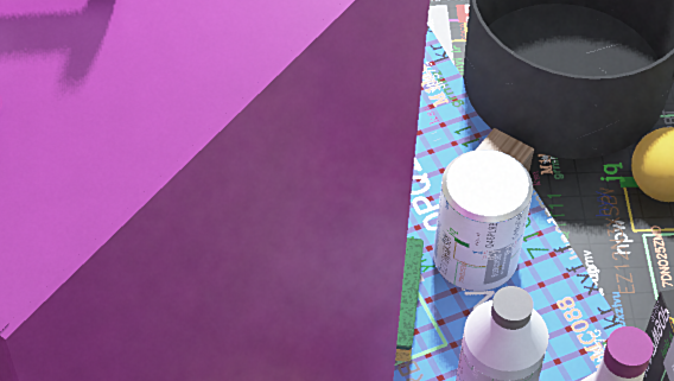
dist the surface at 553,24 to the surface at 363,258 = 69 cm
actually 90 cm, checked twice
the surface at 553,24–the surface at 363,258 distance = 90 cm
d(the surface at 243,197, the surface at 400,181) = 23 cm
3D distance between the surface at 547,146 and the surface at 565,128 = 4 cm
